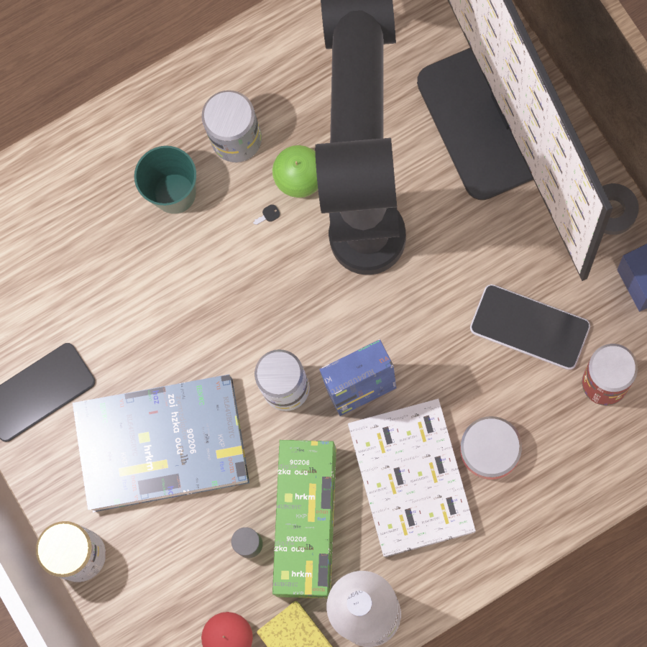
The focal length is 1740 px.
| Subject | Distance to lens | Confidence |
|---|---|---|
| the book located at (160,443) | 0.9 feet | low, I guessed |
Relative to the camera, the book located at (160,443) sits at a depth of 7.9 feet.
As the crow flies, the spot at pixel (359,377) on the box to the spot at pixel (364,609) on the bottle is 1.1 feet.
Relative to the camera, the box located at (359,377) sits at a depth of 7.5 feet.
